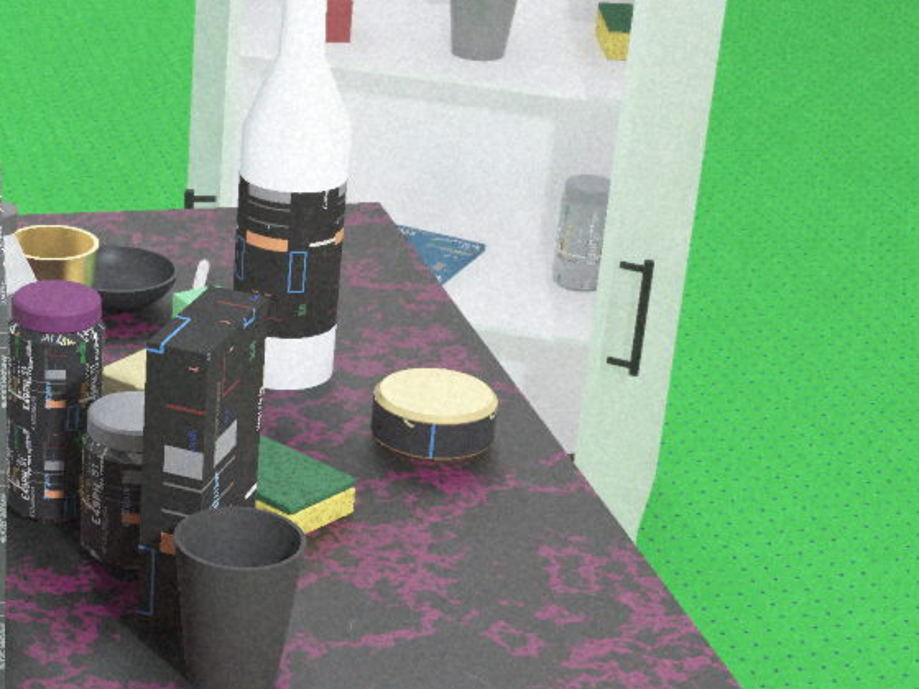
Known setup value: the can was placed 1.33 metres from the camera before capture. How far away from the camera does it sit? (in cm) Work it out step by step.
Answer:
Distance from the camera = 133.0 cm (as stated)
So the depth is 133.0 cm.
